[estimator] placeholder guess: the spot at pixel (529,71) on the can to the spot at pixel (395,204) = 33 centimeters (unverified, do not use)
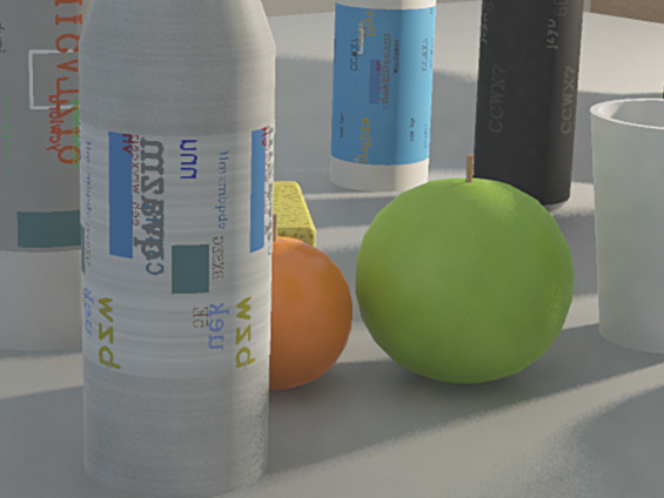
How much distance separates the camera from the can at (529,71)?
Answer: Depth: 87.1 centimeters.
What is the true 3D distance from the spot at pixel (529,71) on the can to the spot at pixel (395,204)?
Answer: ~27.3 centimeters
